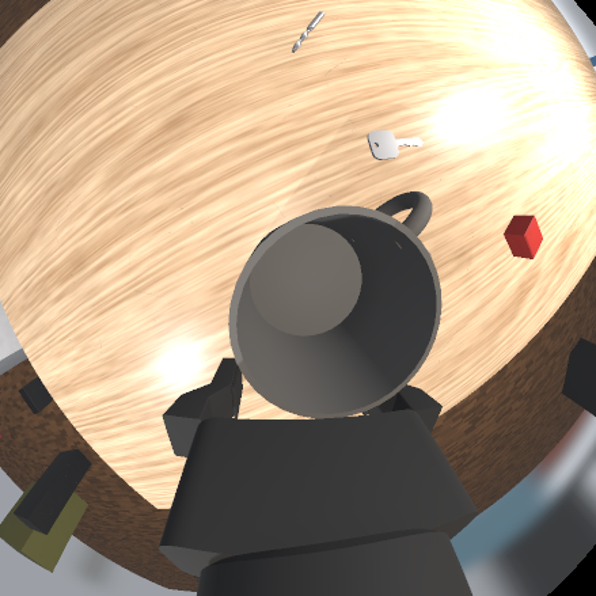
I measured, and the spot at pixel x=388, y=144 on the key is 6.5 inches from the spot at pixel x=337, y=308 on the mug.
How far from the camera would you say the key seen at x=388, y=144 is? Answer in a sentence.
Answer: It's 8.2 inches away.
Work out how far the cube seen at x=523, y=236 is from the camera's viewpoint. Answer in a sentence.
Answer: The depth is 8.6 inches.
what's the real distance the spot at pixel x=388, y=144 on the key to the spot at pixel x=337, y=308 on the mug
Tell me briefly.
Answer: Straight line: 6.5 inches.
